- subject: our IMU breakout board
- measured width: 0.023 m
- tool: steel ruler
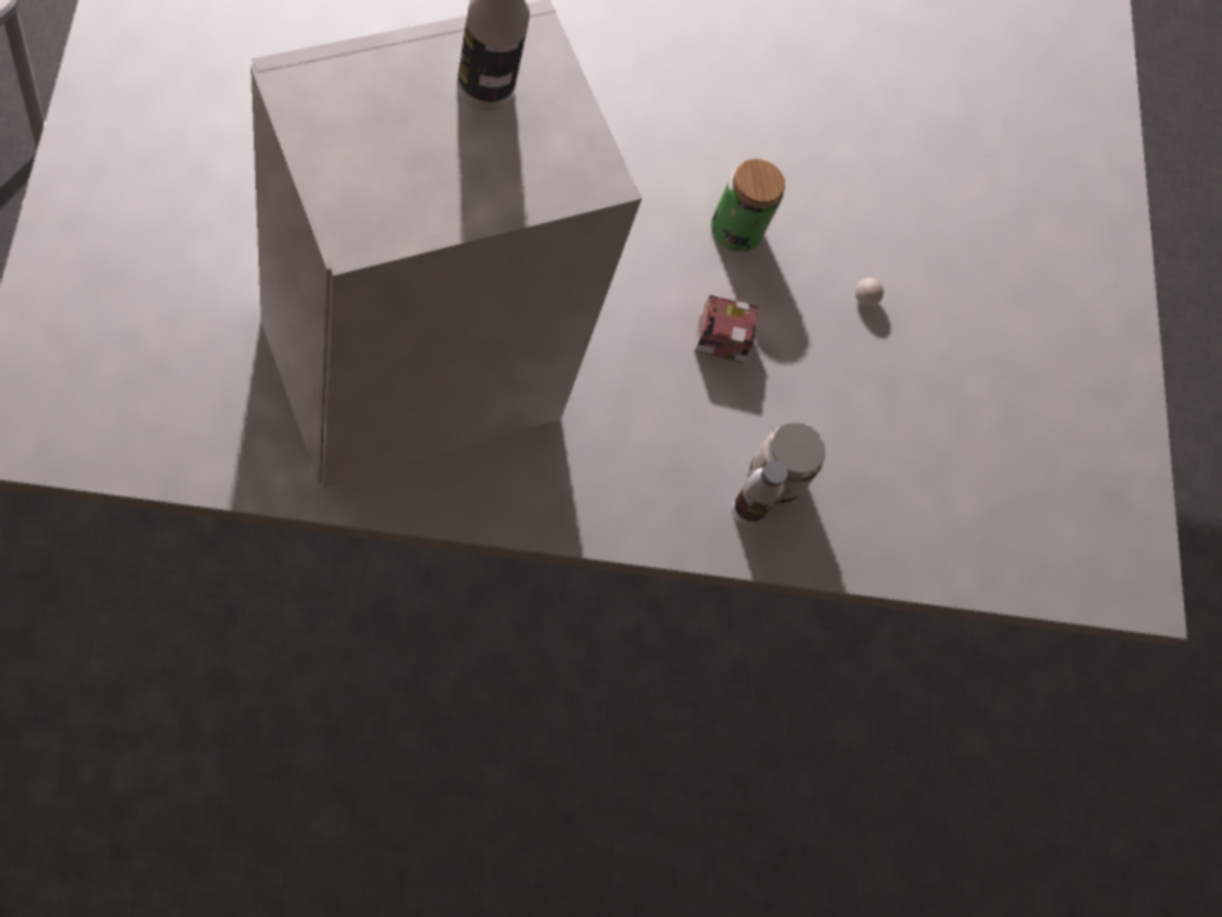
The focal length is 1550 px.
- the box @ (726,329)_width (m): 0.07
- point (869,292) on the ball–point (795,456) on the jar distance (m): 0.33
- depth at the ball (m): 2.14
